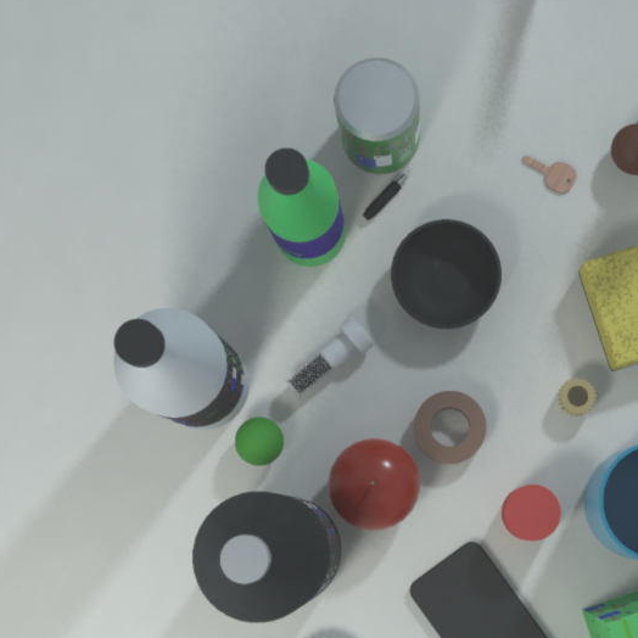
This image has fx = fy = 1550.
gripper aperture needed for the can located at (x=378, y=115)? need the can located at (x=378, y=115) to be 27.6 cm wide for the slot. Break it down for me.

Depth ≈ 118.9 cm
Opposite edges: (336, 115), (419, 115)
Size in the image = 419 − 336 = 83 px
Actual size = depth × size in the image ÷ focal length = 118.9 × 83 ÷ 1550 = 6.4 cm
